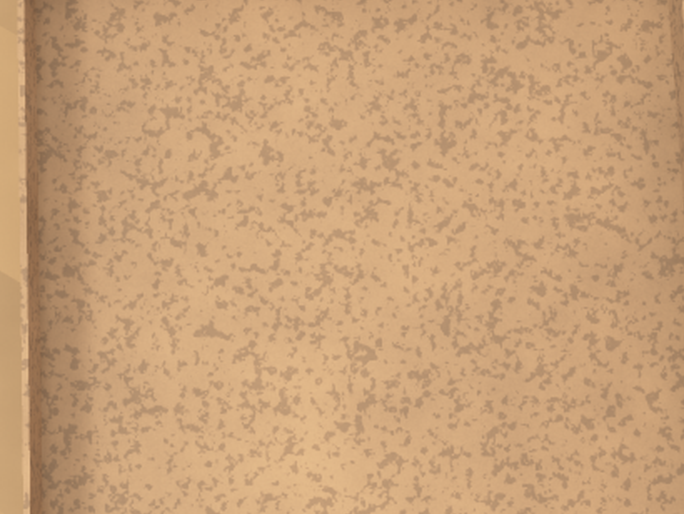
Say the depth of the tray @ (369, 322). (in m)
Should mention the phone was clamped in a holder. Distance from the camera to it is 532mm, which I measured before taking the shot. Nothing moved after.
0.532 m
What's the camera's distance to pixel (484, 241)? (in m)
0.537 m
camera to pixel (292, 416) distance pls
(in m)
0.527 m
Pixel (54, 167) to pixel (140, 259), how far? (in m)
0.037 m
